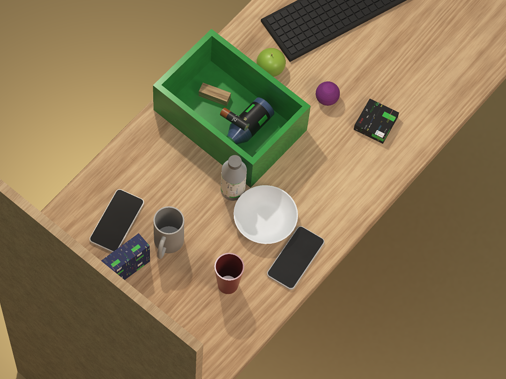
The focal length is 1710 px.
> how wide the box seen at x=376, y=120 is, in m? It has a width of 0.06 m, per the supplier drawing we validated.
0.06
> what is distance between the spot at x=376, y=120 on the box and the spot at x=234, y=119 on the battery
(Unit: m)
0.26
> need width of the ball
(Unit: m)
0.04
